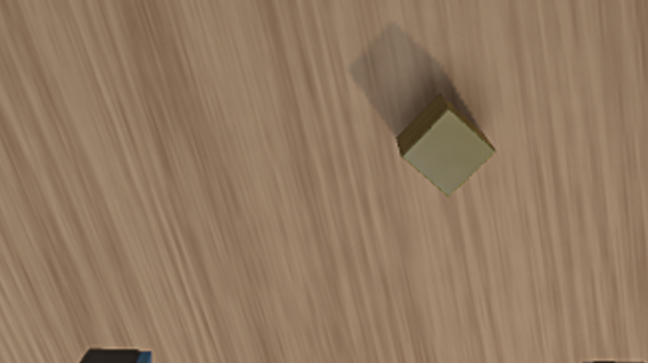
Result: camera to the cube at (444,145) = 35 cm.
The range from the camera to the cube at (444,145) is 35 cm.
